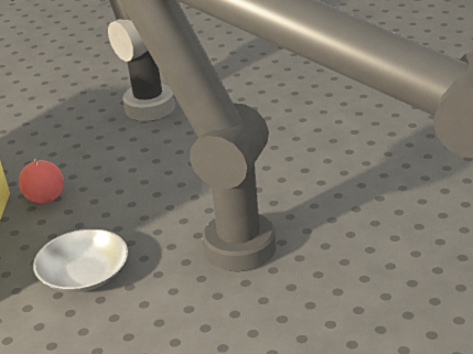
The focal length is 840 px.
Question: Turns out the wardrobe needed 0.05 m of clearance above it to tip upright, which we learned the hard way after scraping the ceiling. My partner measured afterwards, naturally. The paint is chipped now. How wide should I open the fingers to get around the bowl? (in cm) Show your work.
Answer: Distance from the camera ≈ 116.3 cm
Edge pixels: (35, 272), (126, 249)
Apparent size = √((126 - 35)² + (272 - 249)²) = 94 px
True size = distance from the camera × apparent size / focal length = 116.3 × 94 / 840 = 13.0 cm
